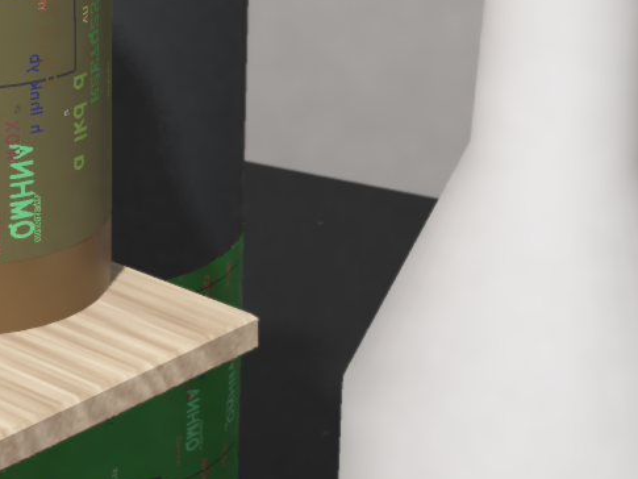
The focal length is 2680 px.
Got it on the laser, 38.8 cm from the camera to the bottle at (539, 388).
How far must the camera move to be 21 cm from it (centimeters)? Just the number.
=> 17.8
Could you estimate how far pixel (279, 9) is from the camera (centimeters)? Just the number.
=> 253.8
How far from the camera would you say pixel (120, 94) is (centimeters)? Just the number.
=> 49.1
